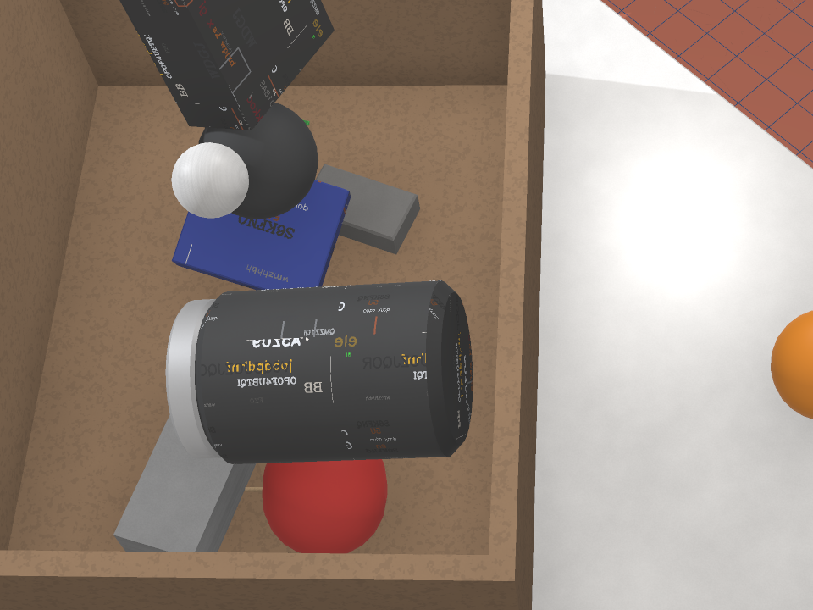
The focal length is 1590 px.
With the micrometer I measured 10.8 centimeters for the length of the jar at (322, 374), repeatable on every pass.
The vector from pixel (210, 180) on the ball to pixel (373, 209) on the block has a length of 10.6 centimeters.
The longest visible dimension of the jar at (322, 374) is 10.8 centimeters.
